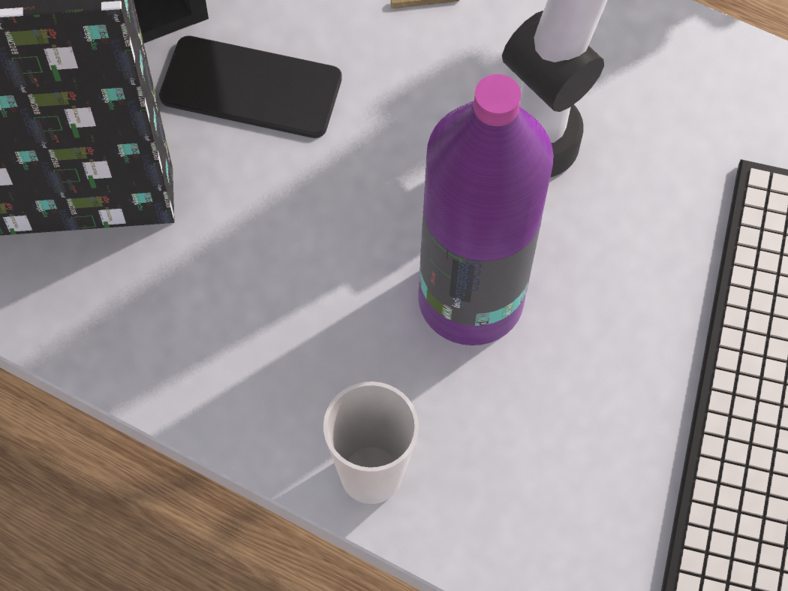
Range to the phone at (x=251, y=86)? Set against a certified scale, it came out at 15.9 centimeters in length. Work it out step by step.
True size = 15.9 cm (as stated)
Opposite edges: (168, 68), (334, 104)
Size in the image = sqrt((334 - 168)**2 + (104 - 68)**2) = 170 px
Focal length ~ 1570 px
Depth = focal length * true size / size in the image = 1570 * 15.9 / 170 = 146.8 cm
